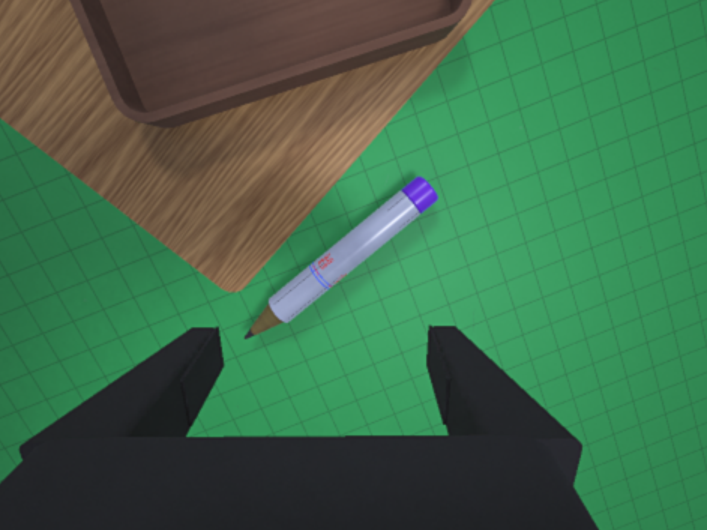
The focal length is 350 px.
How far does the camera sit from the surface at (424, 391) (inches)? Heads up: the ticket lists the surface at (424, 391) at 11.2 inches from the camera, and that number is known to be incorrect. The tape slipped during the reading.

8.6

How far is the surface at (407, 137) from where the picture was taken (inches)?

7

